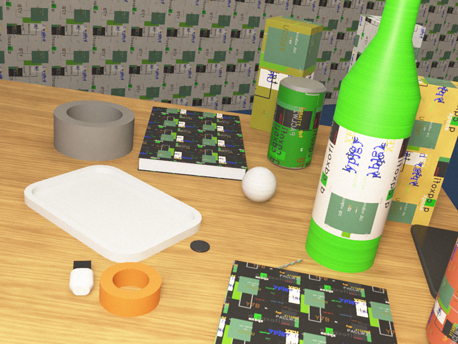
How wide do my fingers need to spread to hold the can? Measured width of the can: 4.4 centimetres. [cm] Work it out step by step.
Actual size: about 4.4 cm (your figure)
Answer: 4.4 cm
